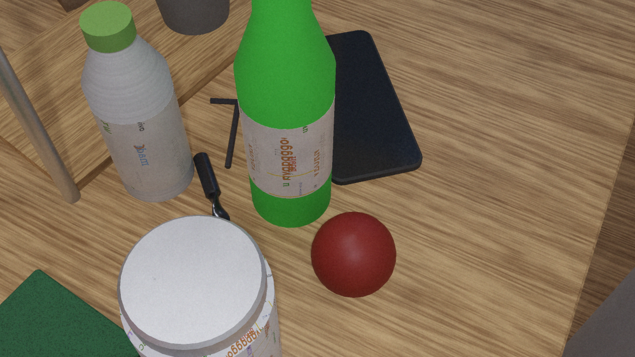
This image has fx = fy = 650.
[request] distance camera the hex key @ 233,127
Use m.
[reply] 0.525
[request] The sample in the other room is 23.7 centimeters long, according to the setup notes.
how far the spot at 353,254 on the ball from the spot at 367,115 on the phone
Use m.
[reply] 0.158
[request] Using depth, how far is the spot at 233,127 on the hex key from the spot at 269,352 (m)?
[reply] 0.222
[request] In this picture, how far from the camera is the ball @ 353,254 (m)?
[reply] 0.405
